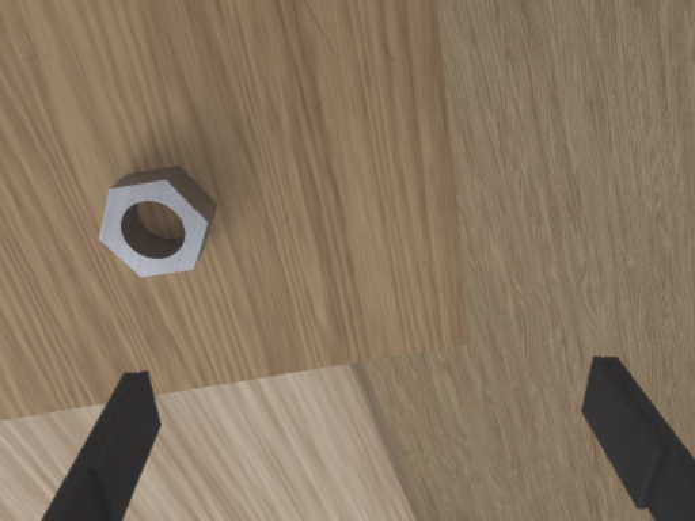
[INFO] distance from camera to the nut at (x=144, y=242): 8.9in
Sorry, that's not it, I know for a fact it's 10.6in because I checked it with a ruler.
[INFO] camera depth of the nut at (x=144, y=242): 10.6in
